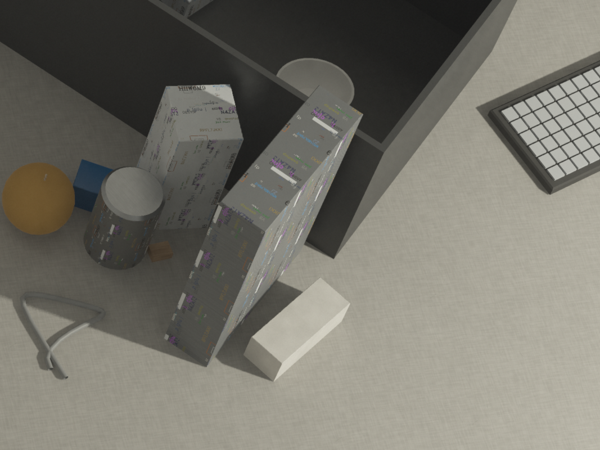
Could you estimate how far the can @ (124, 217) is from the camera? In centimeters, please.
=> 366 cm
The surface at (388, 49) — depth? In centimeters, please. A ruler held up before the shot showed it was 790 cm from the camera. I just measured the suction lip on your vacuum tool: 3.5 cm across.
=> 790 cm
